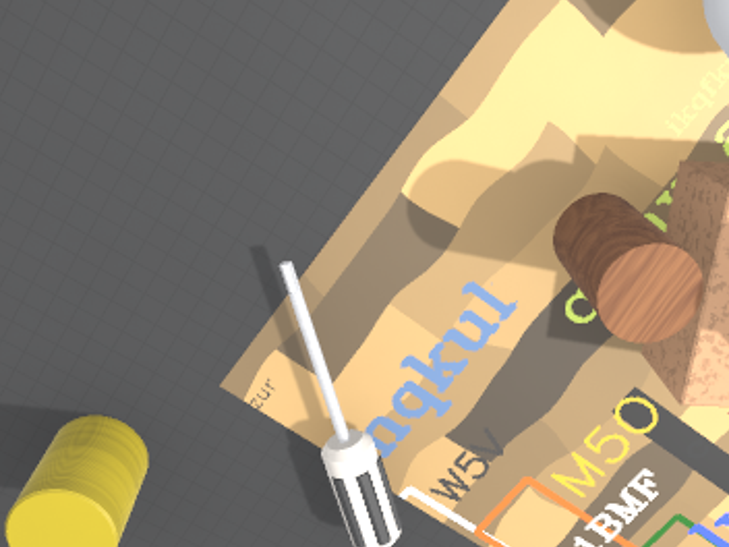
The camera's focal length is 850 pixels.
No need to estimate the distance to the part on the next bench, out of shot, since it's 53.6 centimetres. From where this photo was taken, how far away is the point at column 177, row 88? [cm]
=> Roughly 26.5 centimetres
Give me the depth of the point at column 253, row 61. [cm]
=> Roughly 26.3 centimetres
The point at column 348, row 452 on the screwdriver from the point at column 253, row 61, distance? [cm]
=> Roughly 13.2 centimetres
